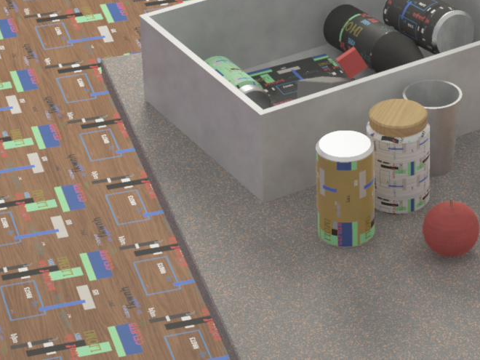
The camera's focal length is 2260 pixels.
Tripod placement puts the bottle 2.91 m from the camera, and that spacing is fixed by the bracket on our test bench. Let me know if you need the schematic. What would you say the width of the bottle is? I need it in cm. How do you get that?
Distance from the camera: about 291.0 cm (given)
Endpoints: (363, 59), (383, 23)
Apparent size = sqrt((383 - 363)^2 + (59 - 23)^2) = 41 px
Real size = distance from the camera * apparent size / focal length = 291.0 * 41 / 2260 = 5.3 cm
